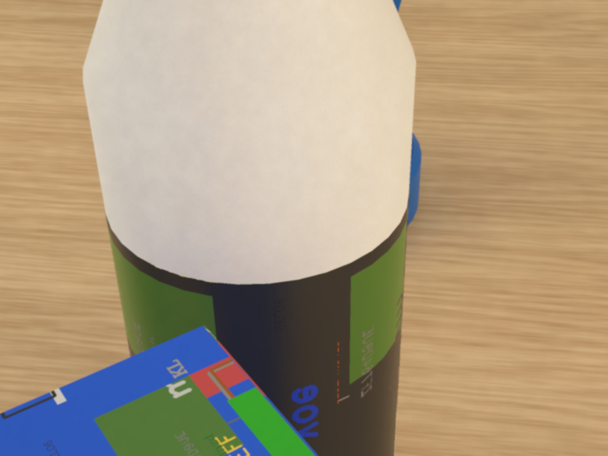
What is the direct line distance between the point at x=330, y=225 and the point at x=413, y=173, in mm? 263
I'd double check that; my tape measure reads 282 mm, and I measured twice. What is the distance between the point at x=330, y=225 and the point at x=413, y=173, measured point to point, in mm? 282
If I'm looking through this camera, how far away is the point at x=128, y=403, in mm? 171
